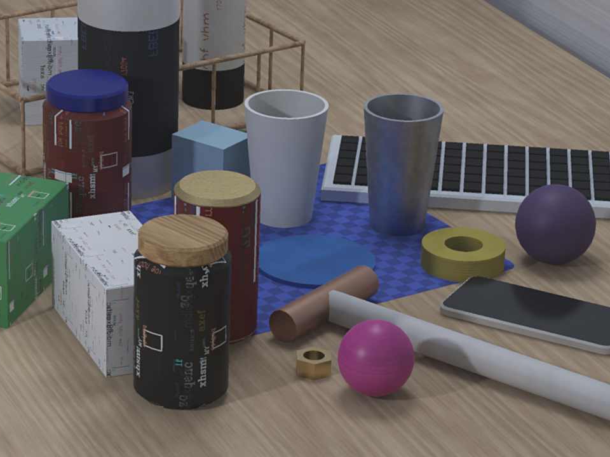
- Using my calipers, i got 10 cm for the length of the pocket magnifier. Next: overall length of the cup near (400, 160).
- 12 cm
